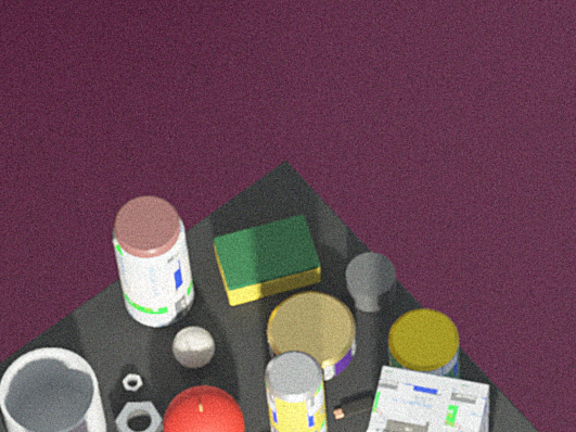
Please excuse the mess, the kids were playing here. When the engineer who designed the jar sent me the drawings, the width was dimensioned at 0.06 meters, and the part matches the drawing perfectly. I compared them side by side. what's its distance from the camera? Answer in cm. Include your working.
True span ~ 6.0 cm (your figure)
Endpoints: (118, 267), (187, 254)
Span in pixels = sqrt((187 - 118)**2 + (267 - 254)**2) = 70 px
Focal length ~ 3450 px
Depth = focal length * true span / span in pixels = 3450 * 6.0 / 70 = 295.7 cm
